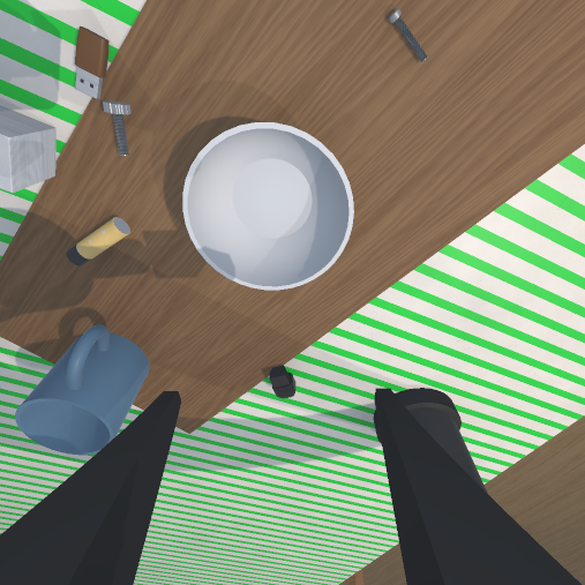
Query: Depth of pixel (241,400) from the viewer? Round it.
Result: Around 36 centimeters
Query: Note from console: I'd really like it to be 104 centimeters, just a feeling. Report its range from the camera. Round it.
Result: Around 36 centimeters
